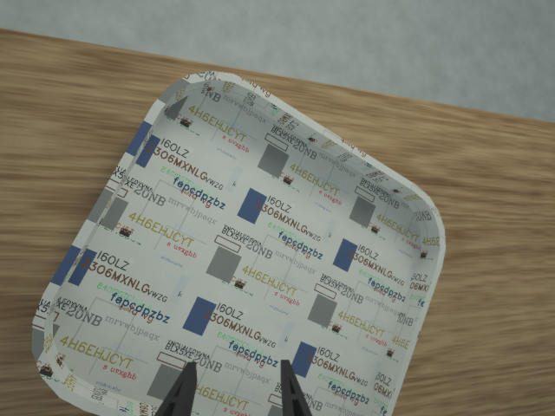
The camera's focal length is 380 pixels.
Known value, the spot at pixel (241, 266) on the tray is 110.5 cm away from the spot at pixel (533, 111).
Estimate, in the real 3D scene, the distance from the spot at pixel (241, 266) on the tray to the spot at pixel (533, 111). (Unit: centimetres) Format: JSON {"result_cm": 110.5}
